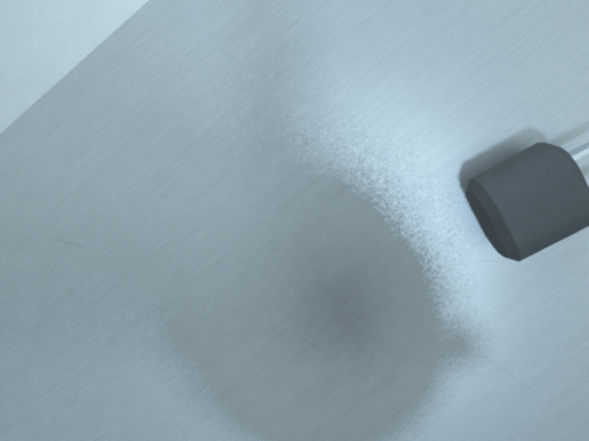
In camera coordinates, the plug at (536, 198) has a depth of 137 mm.
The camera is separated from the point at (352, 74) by 158 mm.
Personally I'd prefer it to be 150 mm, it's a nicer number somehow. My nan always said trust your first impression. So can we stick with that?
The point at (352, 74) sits 158 mm from the camera.
